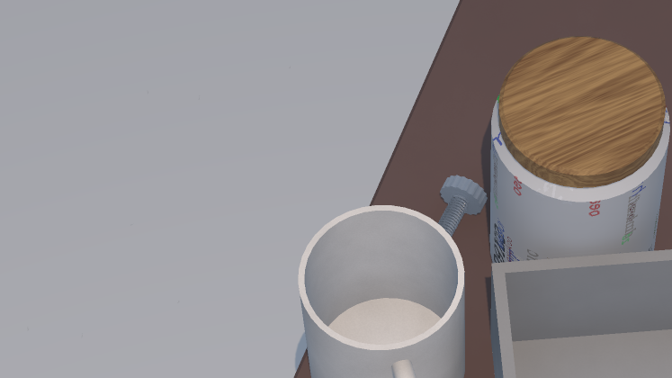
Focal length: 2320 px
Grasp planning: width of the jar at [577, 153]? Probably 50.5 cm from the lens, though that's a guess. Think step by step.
Depth ≈ 109.7 cm
Endpoints: (491, 149), (667, 149)
Size in the image = 667 − 491 = 176 px
True size = depth × size in the image / focal length = 109.7 × 176 / 2320 = 8.3 cm
